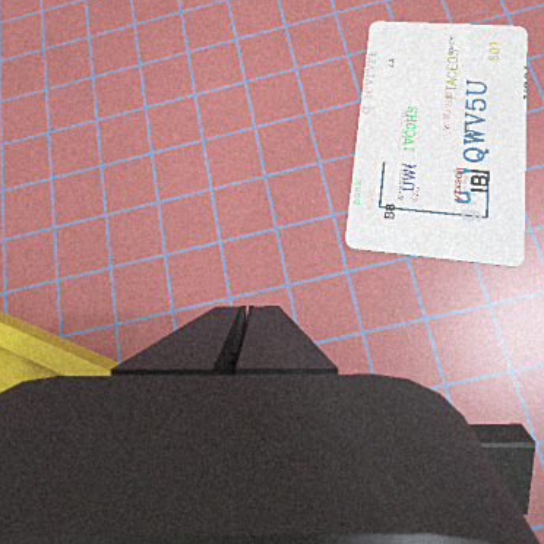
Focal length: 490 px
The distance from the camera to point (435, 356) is 14.7 cm.
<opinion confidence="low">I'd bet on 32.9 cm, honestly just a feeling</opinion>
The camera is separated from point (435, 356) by 14.7 cm.
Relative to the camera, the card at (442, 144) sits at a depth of 15.8 cm.
